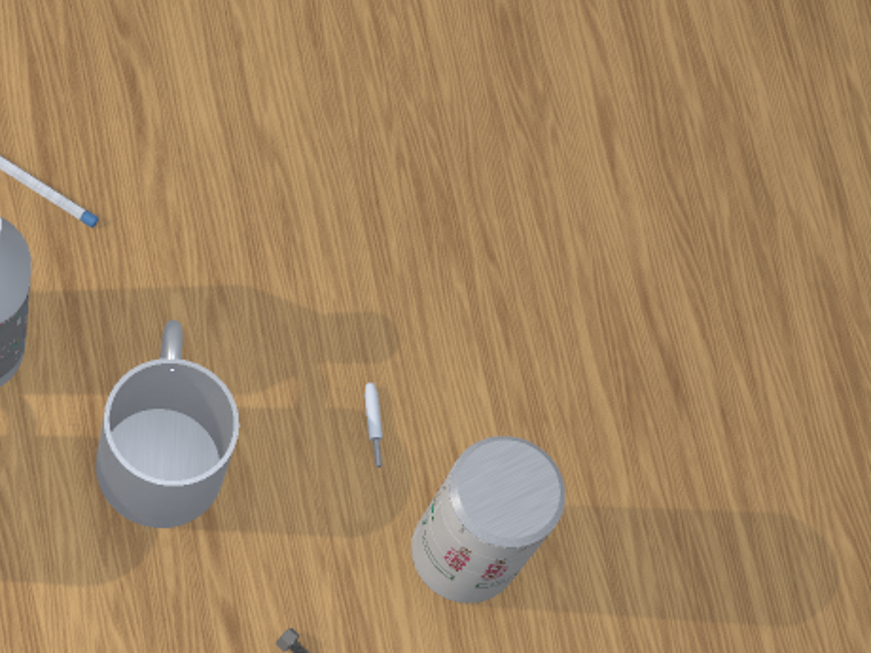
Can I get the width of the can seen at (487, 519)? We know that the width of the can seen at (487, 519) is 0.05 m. 0.05 m.
